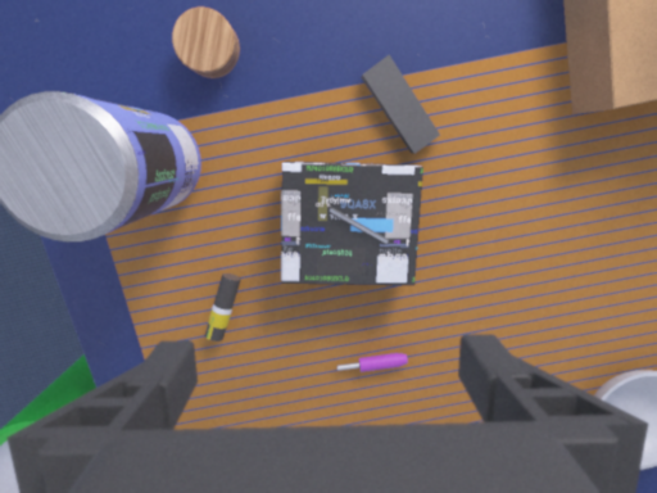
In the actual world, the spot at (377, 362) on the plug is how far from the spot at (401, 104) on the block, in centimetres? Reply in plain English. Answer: From the spot at (377, 362) on the plug to the spot at (401, 104) on the block it is 19.1 cm.
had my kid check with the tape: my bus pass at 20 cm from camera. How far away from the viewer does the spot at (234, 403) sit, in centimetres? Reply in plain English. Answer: The scene depth at the spot at (234, 403) is 35.5 cm.
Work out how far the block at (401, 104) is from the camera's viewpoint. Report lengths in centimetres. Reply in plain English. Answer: The block at (401, 104) has a depth from the camera of 29.7 cm.
